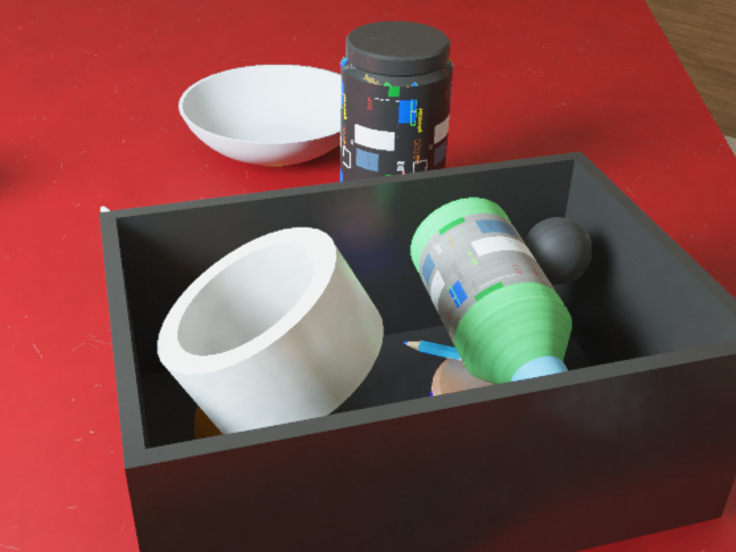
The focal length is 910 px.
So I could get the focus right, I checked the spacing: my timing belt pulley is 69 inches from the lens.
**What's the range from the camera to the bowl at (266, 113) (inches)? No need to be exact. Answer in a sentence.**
Seen from the camera, the bowl at (266, 113) lies at a depth of 35 inches.

